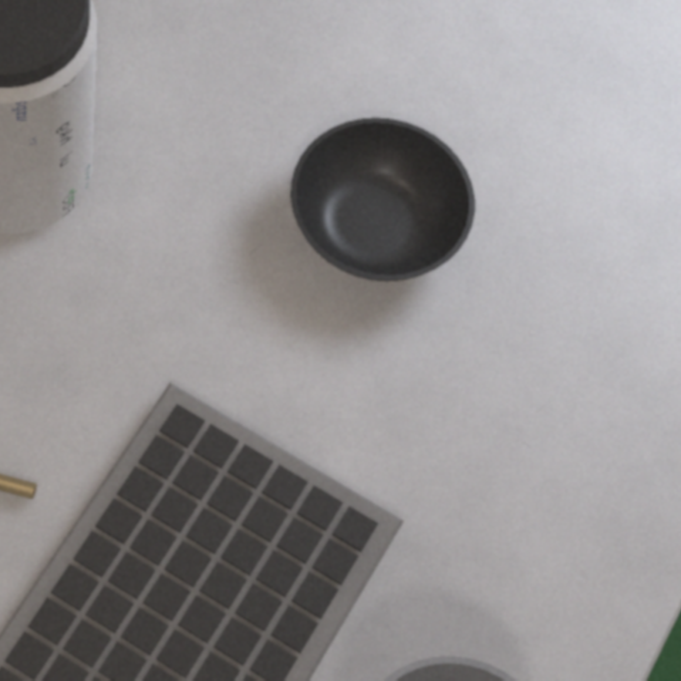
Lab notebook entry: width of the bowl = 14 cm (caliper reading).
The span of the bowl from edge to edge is 14 cm.
